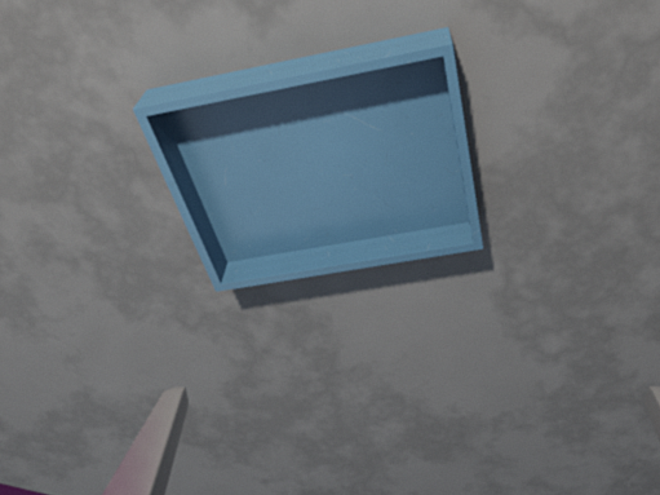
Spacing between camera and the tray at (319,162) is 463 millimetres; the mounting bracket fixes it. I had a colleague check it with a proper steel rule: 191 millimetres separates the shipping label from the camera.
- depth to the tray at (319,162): 463 millimetres
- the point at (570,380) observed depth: 584 millimetres
